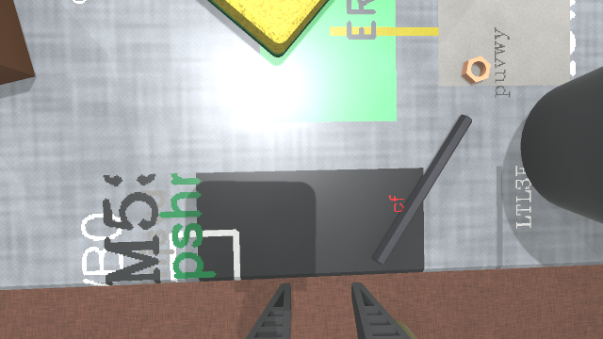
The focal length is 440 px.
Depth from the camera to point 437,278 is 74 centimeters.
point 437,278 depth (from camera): 74 centimeters
